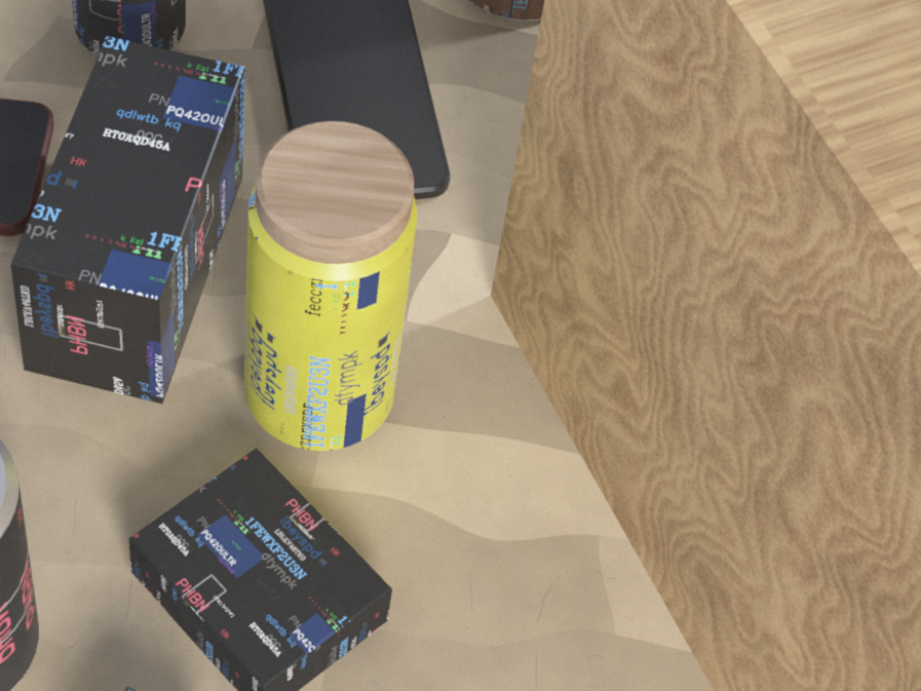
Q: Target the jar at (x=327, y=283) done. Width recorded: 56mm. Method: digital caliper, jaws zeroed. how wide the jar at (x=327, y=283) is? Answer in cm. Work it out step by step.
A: Actual span ~ 5.6 cm, as given
There's nothing to calculate: the width is 5.6 cm.
